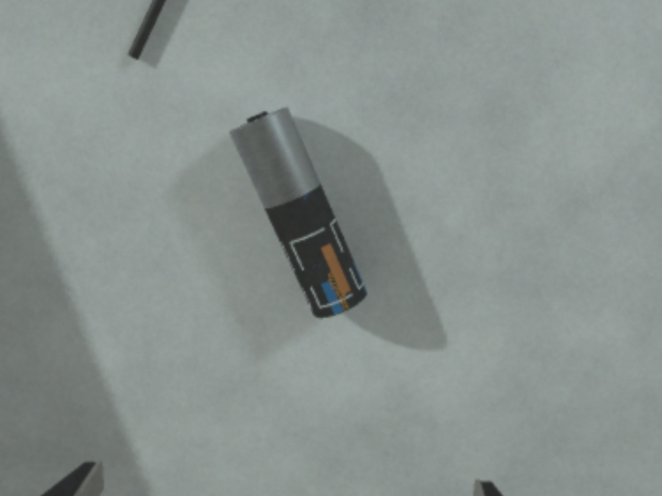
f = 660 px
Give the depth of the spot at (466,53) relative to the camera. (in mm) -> 221 millimetres
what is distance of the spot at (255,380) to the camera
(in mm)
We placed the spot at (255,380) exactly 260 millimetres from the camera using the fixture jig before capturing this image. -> 260 millimetres
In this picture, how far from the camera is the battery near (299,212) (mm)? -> 218 millimetres
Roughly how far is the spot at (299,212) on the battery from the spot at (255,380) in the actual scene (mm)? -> 78 millimetres
